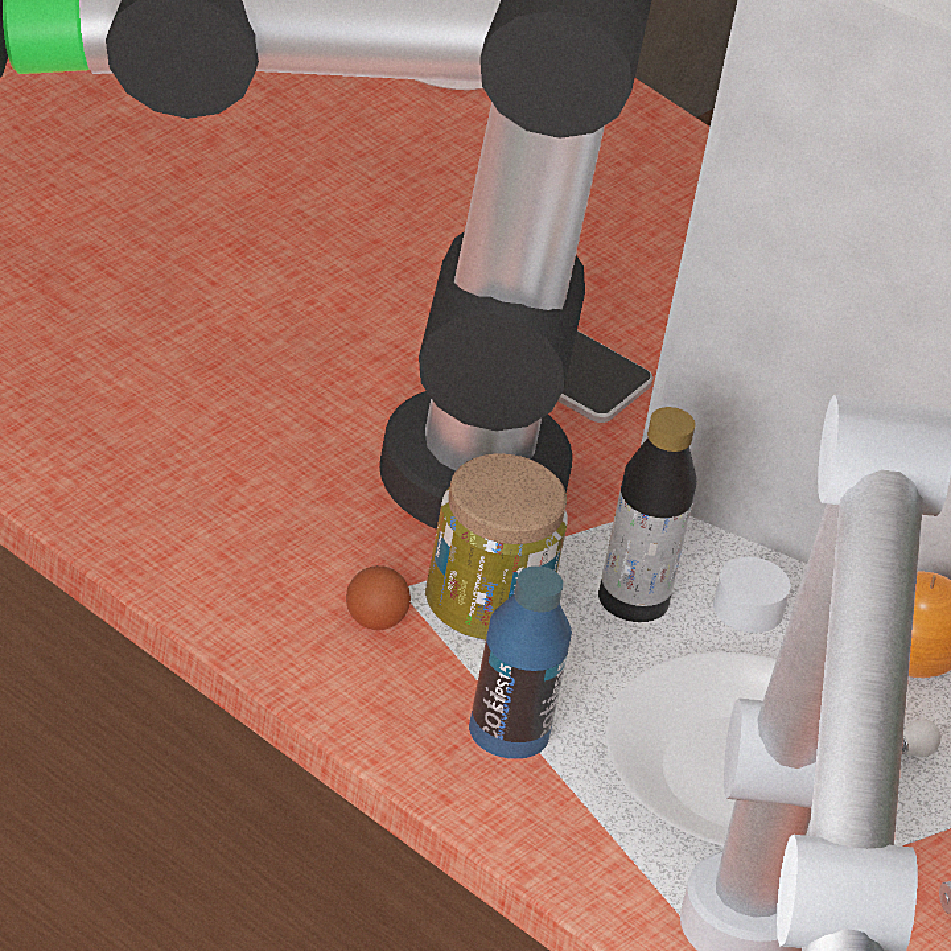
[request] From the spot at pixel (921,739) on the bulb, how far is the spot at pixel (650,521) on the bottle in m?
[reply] 0.2
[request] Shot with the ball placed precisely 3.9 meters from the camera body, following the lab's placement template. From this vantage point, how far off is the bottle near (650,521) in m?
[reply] 3.9
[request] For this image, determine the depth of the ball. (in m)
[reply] 3.9
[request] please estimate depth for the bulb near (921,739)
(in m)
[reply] 3.9
